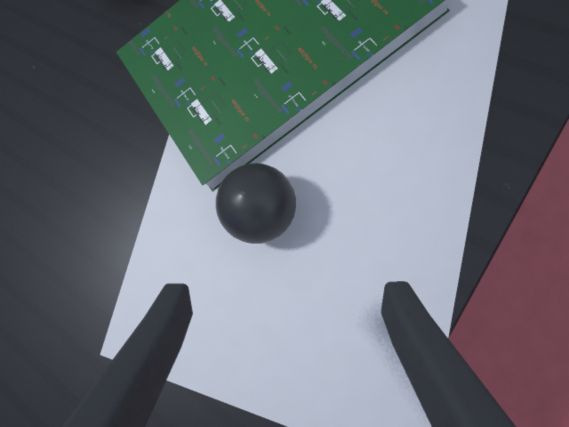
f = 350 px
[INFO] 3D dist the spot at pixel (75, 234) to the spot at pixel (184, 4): 23 centimeters
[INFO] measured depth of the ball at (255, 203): 22 centimeters
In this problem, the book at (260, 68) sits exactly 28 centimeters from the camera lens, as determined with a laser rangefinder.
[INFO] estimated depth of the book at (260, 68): 28 centimeters
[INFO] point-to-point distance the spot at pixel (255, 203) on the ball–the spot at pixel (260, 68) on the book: 12 centimeters
